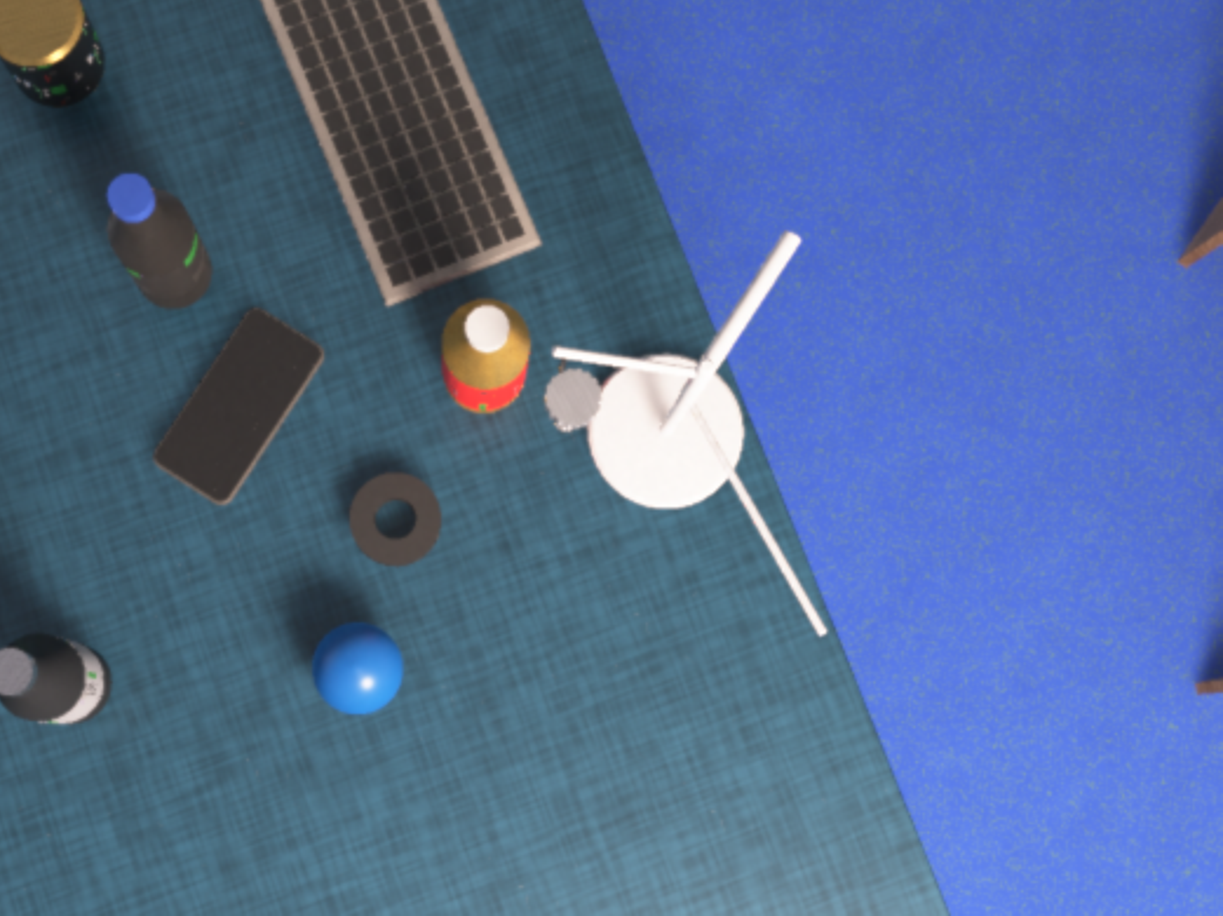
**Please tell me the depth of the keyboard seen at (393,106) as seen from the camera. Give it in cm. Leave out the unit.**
167

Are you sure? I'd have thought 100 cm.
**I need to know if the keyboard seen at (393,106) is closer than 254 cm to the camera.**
Yes.

